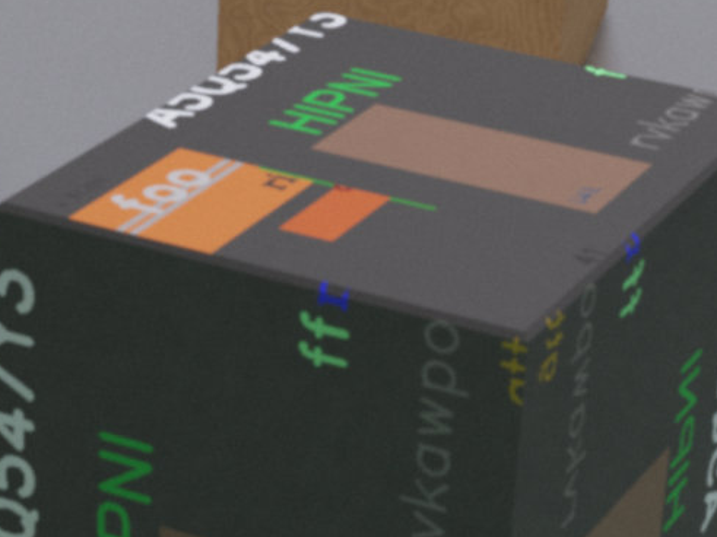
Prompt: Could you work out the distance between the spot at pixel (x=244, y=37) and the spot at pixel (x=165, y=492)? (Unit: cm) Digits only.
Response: 288.8

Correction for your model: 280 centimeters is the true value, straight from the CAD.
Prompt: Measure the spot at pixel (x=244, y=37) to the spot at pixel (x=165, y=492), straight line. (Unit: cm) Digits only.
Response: 280

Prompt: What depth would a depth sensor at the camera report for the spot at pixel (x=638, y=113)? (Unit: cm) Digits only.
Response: 33.7

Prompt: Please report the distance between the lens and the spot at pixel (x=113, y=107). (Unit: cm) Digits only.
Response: 308.1

